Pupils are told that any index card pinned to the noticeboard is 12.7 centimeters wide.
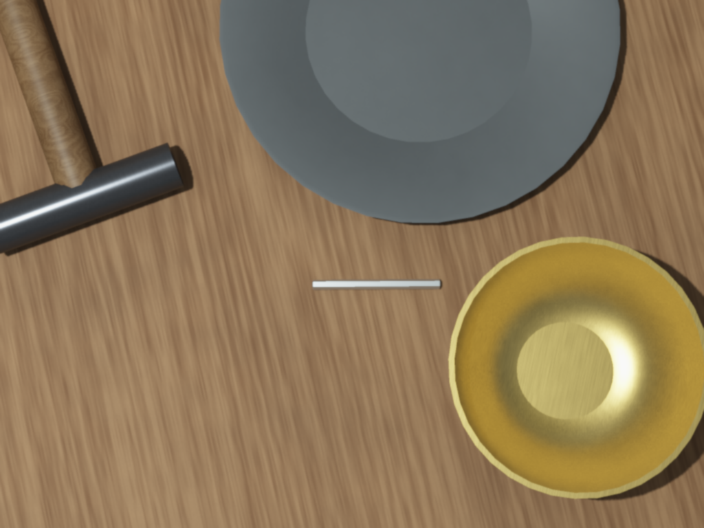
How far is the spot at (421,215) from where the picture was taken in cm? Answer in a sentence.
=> In camera coordinates, the spot at (421,215) has a depth of 81.3 cm.
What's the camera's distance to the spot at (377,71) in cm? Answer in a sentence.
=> The depth of the spot at (377,71) is 83.5 cm.
